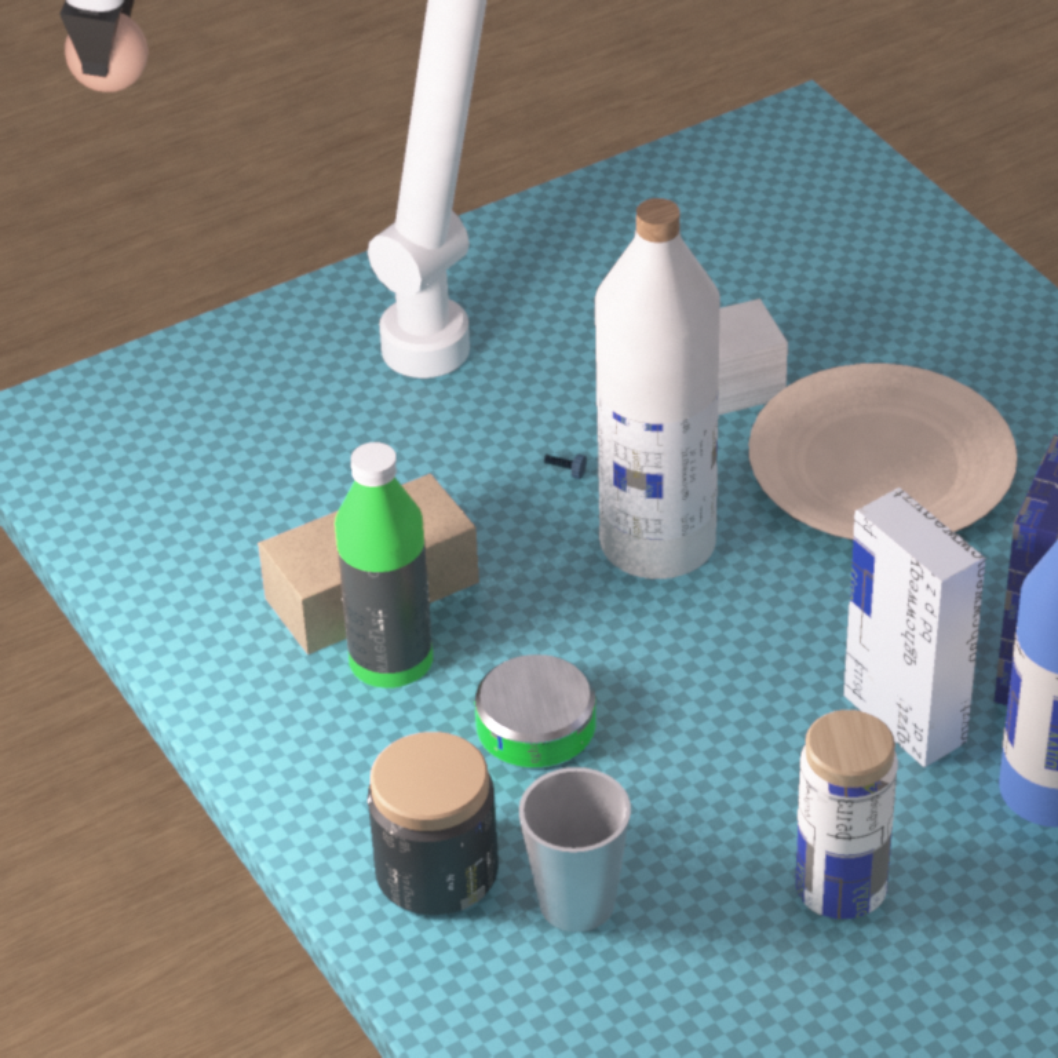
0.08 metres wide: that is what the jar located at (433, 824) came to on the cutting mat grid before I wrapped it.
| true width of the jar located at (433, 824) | 0.08 metres |
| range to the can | 2.08 metres |
